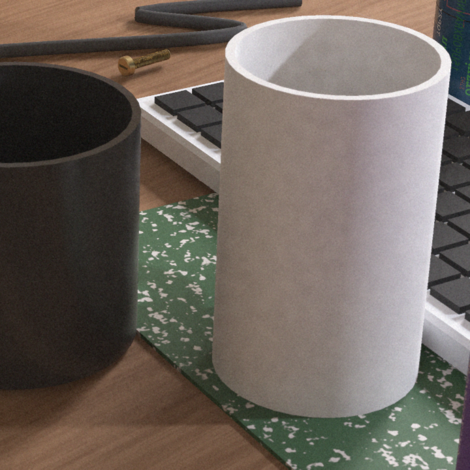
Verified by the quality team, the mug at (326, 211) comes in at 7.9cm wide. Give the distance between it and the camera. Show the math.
Real span = 7.9 cm (from the question)
Opposite edges: (218, 210), (433, 222)
Span in pixels = √((433 - 218)² + (222 - 210)²) = 215 px
Focal length ≈ 1790 px
Distance = focal length · real span / span in pixels = 1790 · 7.9 / 215 = 65.8 cm
